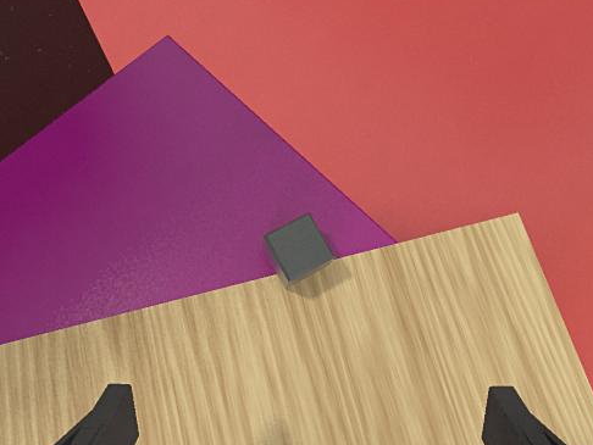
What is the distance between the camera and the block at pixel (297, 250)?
about 0.221 meters
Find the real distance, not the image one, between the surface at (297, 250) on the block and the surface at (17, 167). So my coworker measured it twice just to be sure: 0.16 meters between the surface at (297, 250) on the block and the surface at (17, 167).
0.16 meters
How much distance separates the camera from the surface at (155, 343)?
about 0.226 meters
